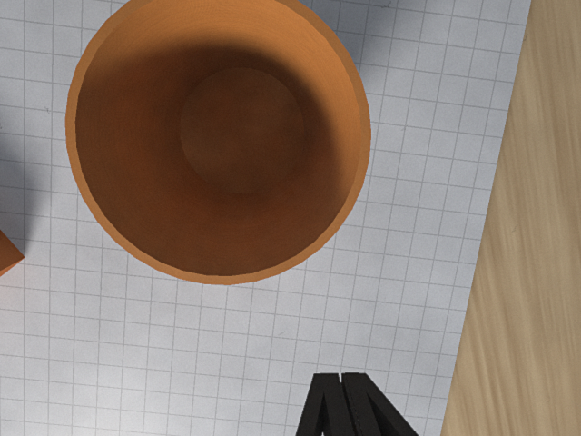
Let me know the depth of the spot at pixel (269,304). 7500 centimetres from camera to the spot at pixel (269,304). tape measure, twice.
I think there's been a mix-up: it looks like 24.1 centimetres, not 7500 centimetres.
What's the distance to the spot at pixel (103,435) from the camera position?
25.5 centimetres.
